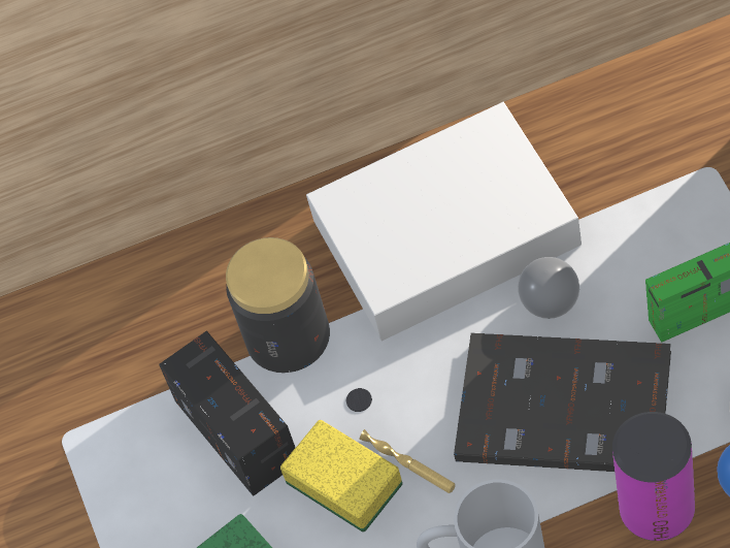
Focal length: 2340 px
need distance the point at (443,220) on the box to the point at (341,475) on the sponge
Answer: 0.27 metres
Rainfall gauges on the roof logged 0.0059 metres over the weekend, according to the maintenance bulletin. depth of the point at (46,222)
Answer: 2.46 metres
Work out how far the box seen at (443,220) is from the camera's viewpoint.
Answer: 2.19 metres
